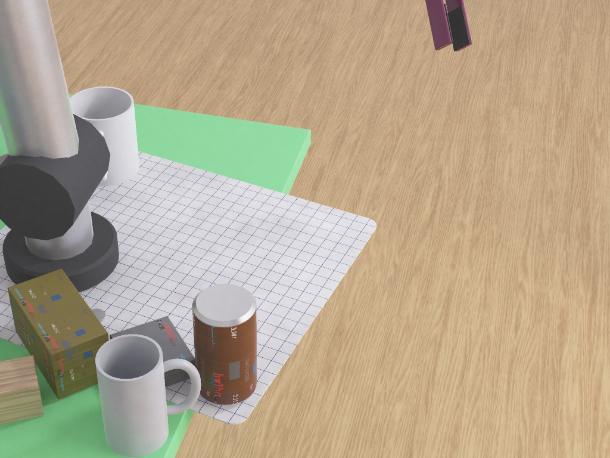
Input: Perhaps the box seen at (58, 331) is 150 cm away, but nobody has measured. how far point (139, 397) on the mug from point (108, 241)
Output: 31.8 cm.
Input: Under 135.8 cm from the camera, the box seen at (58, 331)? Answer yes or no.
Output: Yes.
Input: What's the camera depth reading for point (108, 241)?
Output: 130.1 cm.
